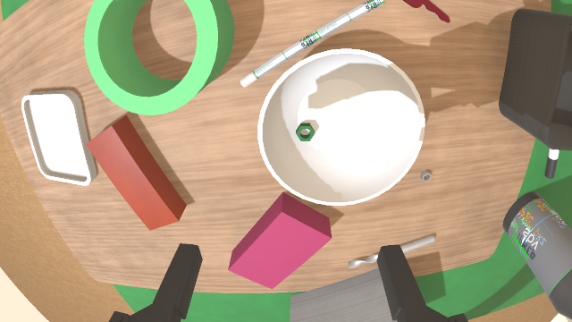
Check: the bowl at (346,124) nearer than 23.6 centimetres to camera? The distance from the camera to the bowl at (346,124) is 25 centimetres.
nope
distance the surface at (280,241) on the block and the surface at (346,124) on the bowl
13.8 centimetres
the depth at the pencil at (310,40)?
21.1 centimetres
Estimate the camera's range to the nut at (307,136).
24.9 centimetres
